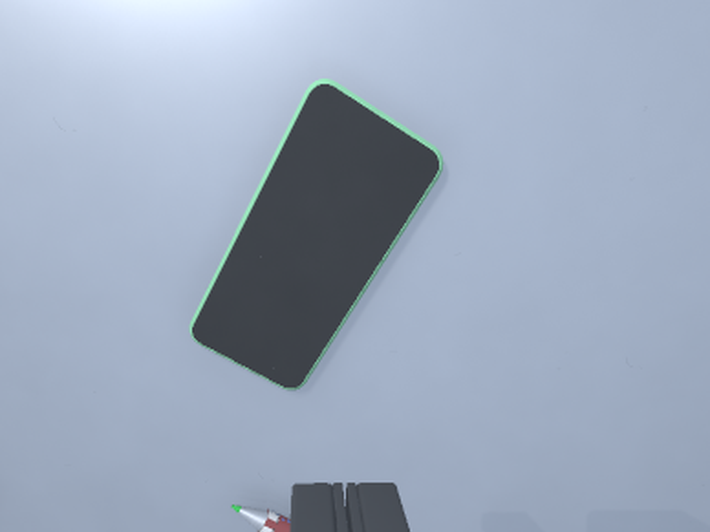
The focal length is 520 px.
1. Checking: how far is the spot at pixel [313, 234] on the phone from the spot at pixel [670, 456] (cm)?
Approximately 24.4cm.
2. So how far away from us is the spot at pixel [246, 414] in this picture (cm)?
Approximately 29.2cm.
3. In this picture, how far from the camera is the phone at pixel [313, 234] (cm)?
Approximately 25.6cm.
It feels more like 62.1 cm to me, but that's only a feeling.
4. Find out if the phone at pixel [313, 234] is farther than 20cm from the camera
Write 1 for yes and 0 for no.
1
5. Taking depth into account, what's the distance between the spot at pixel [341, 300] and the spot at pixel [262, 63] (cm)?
Approximately 11.3cm.
